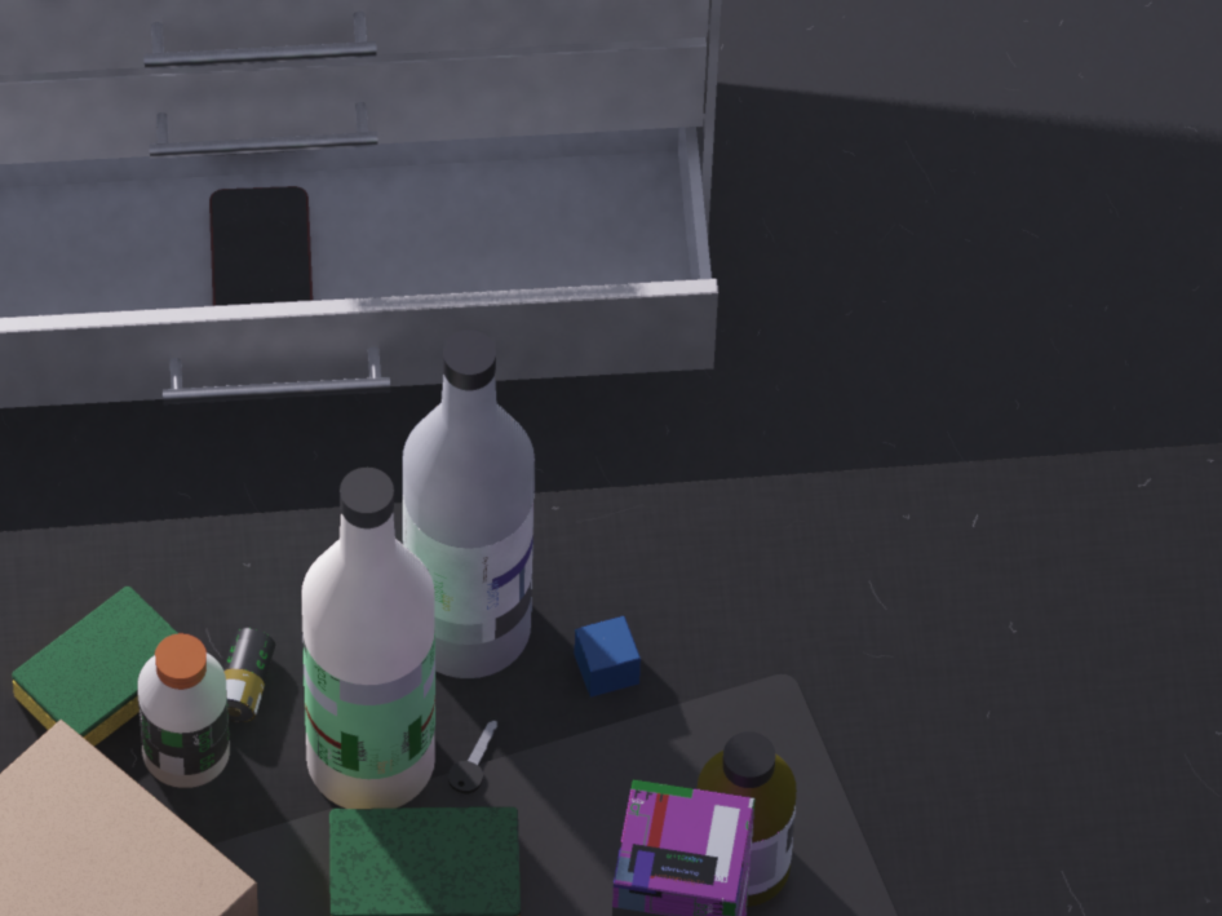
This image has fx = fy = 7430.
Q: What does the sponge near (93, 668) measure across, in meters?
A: Something like 0.07 meters.
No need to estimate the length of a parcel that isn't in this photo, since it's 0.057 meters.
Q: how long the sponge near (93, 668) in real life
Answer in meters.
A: Somewhere around 0.1 meters.
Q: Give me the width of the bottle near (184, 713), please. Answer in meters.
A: Approximately 0.05 meters.
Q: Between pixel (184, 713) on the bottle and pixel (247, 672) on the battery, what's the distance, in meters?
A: Close to 0.09 meters.
